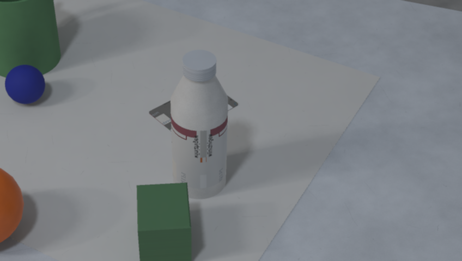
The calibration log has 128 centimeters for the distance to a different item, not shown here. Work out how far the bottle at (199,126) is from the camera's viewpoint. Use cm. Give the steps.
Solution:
True size: about 5.2 cm
Edges: (171, 124), (227, 124)
Size in pixels = 227 - 171 = 56 px
Focal length: about 820 px
Depth = focal length * true size / size in pixels = 820 * 5.2 / 56 = 76.1 cm
